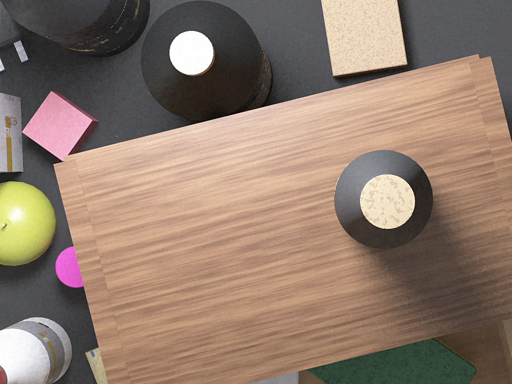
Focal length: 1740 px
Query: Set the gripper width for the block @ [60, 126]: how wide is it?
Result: Something like 4.7 cm.
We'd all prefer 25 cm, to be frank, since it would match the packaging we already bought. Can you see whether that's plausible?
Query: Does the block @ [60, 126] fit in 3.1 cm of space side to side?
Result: no
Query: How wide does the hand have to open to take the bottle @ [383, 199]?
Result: Maybe 5.9 cm.
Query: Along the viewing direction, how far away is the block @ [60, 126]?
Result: Looks like 146.7 cm.
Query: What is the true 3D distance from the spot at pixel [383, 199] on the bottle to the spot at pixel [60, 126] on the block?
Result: I'd say 57.2 cm.
